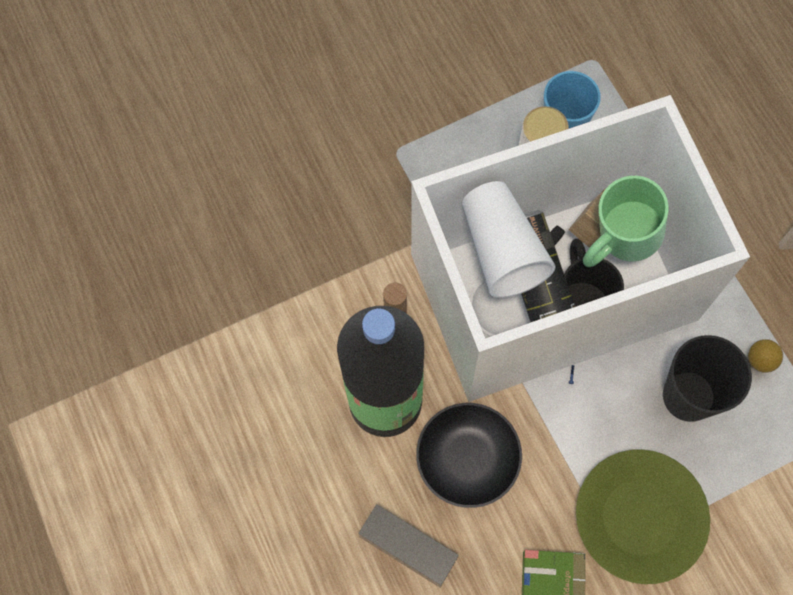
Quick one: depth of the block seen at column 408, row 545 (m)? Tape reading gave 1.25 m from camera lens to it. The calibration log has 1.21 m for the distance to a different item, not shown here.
1.25 m

